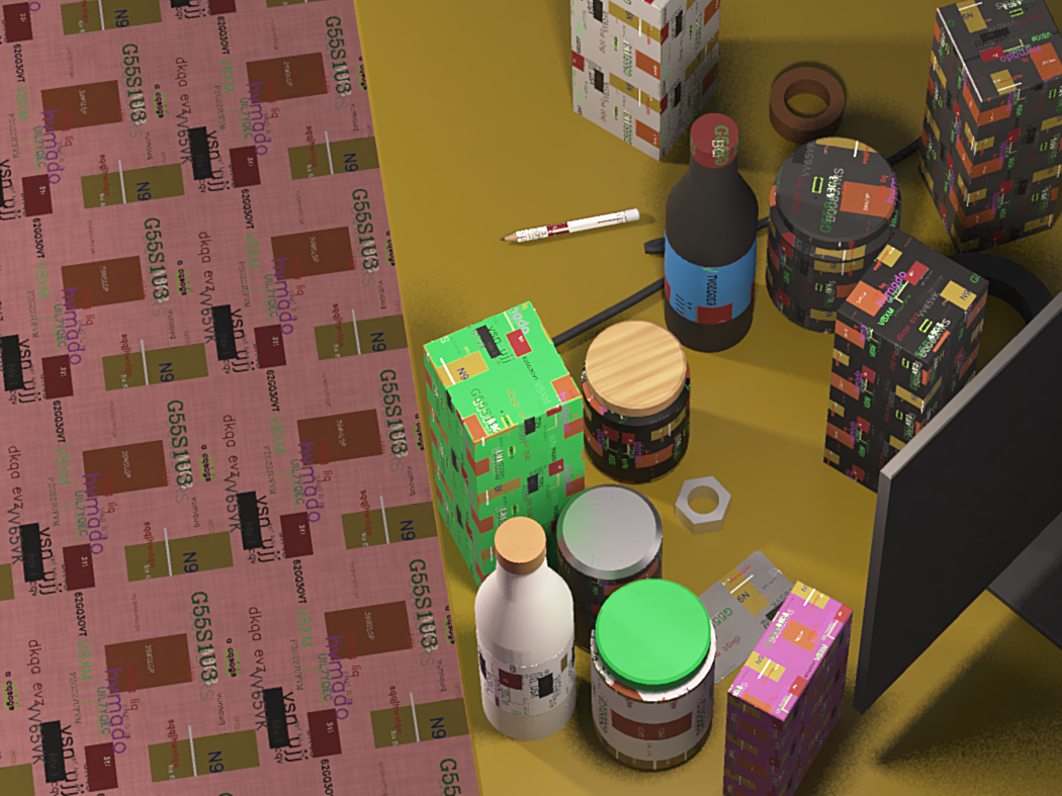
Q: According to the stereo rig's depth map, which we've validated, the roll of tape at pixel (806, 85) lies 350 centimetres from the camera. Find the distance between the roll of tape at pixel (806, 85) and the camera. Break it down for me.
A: Distance = 350.0 cm, as given
So the depth is 350.0 cm.
